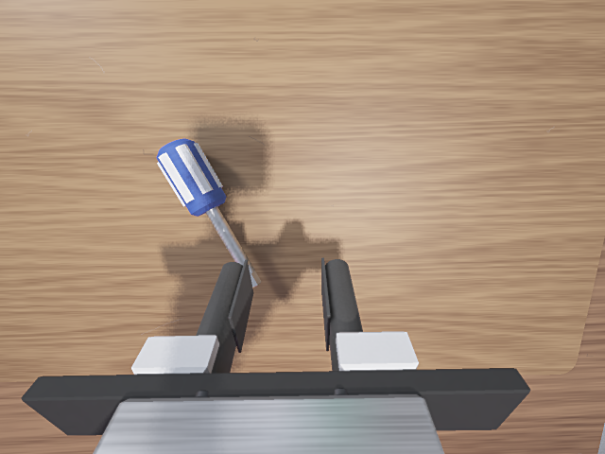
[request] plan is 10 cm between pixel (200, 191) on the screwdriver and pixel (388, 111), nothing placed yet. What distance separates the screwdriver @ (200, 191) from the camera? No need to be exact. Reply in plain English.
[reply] Looks like 16 cm.
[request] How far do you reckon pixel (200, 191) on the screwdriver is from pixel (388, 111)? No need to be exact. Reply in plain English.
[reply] 14 cm
